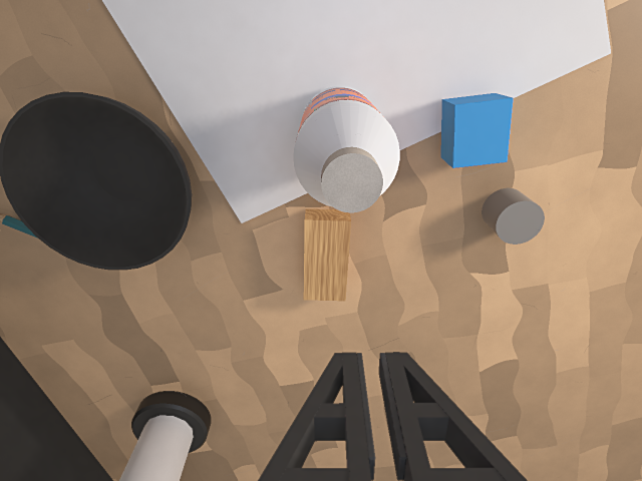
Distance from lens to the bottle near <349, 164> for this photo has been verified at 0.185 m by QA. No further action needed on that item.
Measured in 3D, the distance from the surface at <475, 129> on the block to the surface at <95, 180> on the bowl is 0.32 m.
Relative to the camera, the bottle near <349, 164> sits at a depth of 0.185 m.
